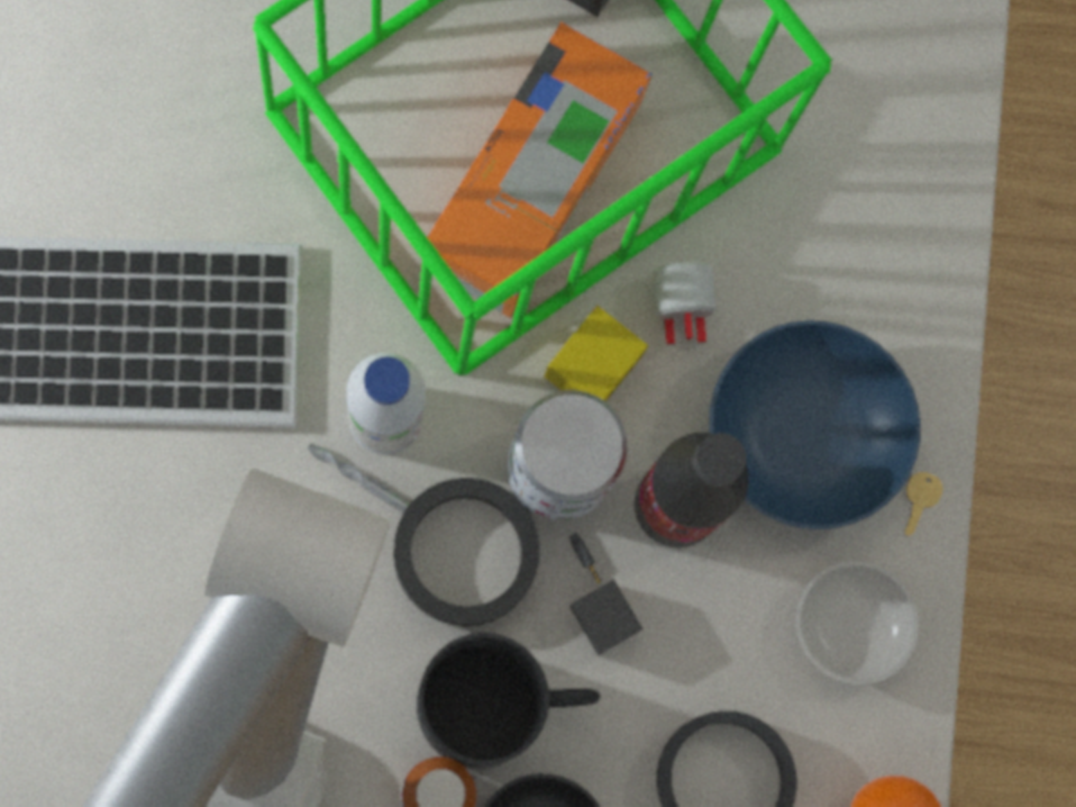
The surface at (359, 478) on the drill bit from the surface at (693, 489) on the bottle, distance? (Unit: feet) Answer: Around 0.9 feet.
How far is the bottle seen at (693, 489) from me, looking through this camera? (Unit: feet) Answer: The bottle seen at (693, 489) sits about 5.3 feet away.
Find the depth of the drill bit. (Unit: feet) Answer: About 5.8 feet.
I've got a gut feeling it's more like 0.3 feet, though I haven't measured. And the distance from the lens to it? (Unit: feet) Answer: It's 5.8 feet away.
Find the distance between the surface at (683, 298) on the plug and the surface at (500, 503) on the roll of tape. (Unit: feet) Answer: Looks like 0.6 feet.
